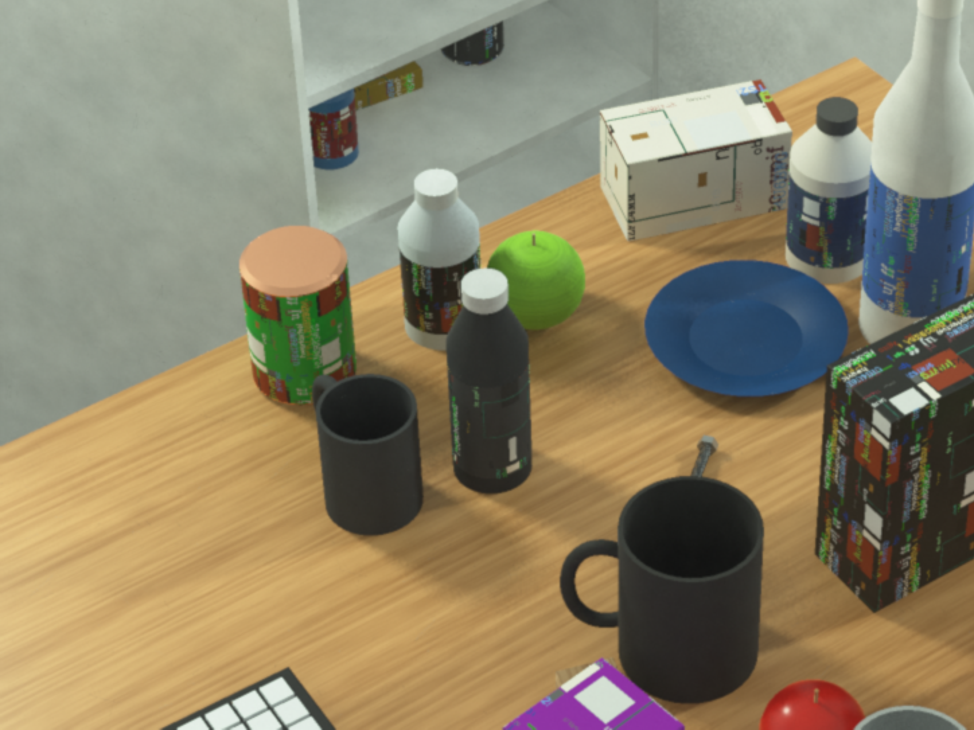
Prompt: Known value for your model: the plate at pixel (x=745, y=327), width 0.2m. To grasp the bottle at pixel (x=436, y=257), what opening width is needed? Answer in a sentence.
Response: For the bottle at pixel (x=436, y=257), the width is 0.08m.

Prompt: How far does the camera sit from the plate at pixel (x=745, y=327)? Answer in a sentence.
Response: The camera depth at the plate at pixel (x=745, y=327) is 2.69m.

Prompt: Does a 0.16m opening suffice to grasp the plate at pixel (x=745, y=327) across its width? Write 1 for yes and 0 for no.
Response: 0

